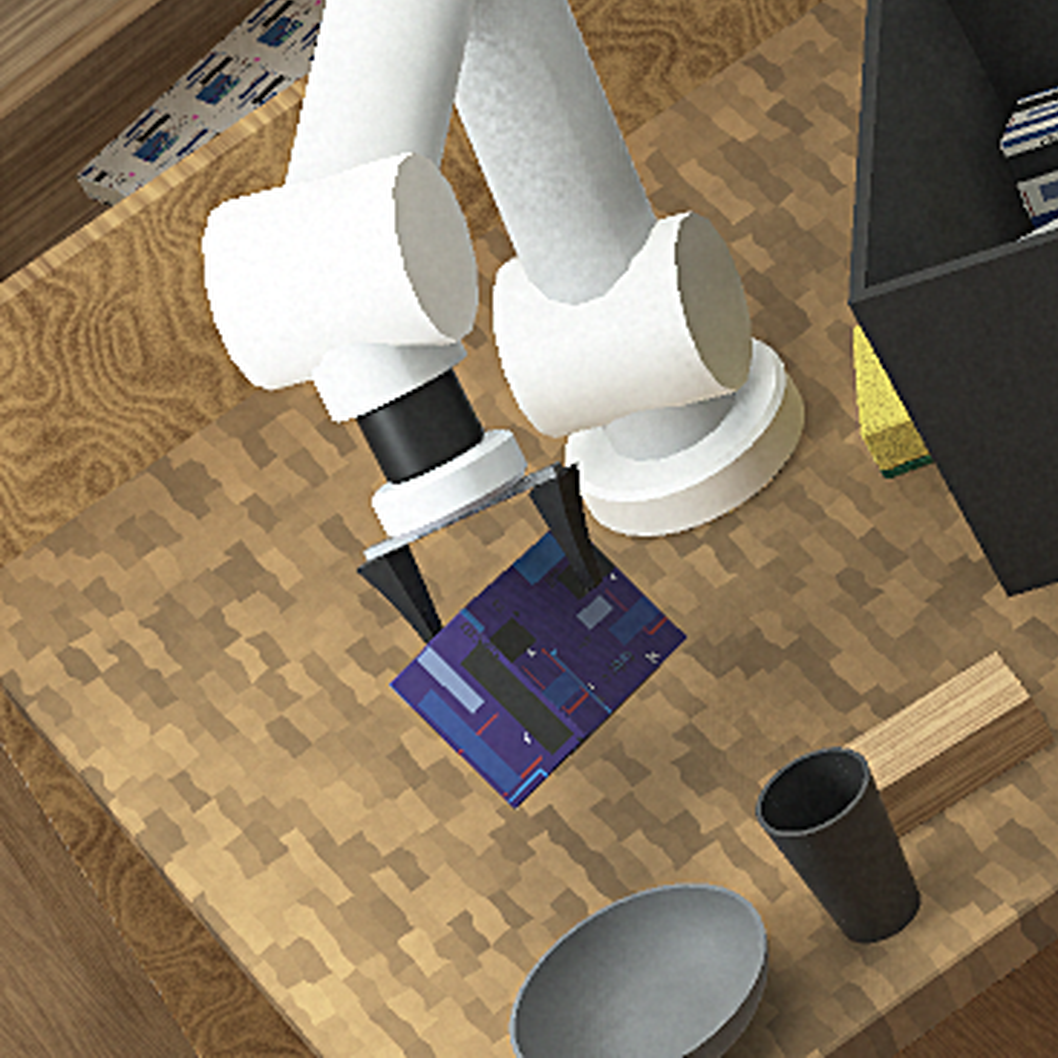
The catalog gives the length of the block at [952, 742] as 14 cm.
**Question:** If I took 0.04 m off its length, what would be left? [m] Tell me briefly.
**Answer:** That would be 0.1 m.

